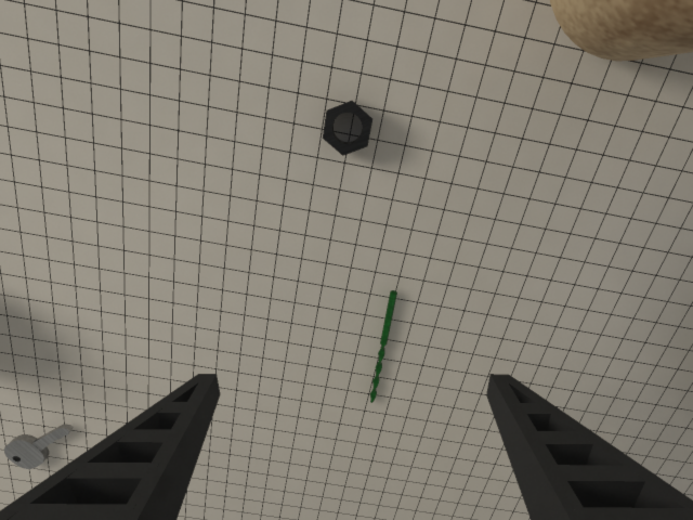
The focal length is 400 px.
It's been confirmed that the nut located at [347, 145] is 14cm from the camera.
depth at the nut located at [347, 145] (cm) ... 14
